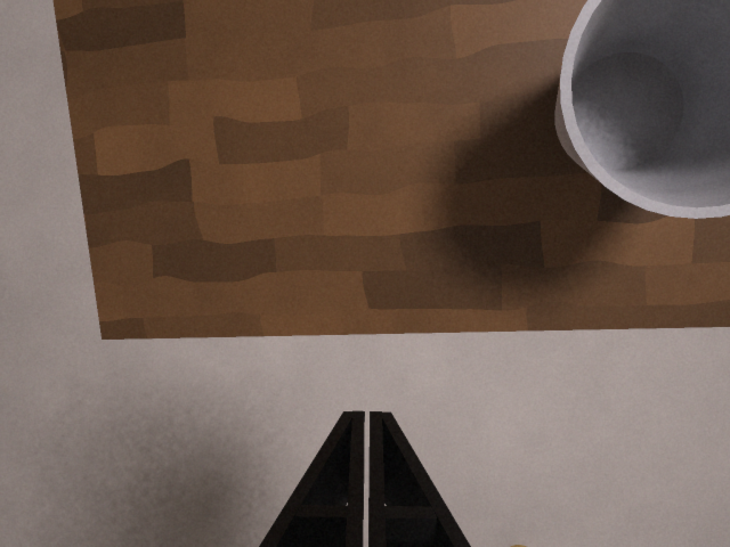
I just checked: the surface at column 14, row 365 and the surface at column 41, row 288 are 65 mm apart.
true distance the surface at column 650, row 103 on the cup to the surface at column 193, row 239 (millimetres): 288
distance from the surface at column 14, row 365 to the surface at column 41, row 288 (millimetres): 65
